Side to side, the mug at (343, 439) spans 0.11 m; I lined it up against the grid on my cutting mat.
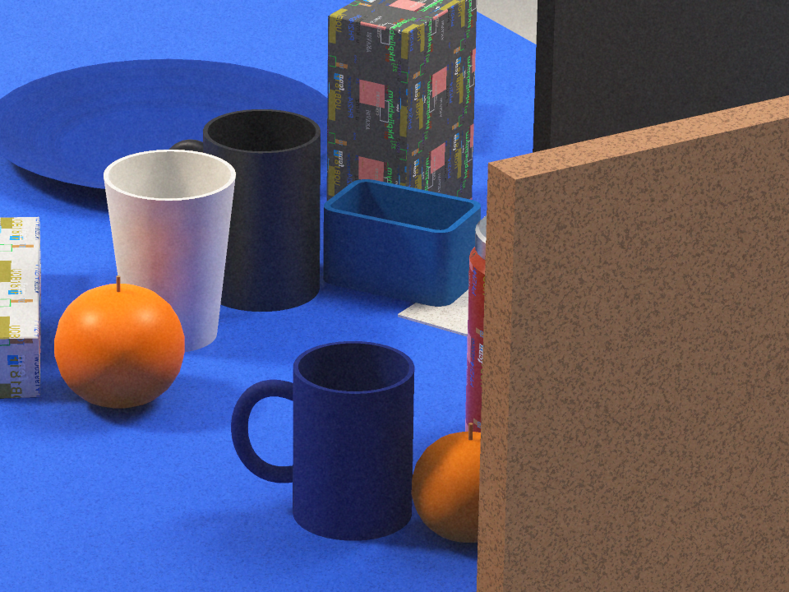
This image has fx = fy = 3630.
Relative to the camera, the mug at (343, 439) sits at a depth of 2.13 m.
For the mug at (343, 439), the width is 0.11 m.
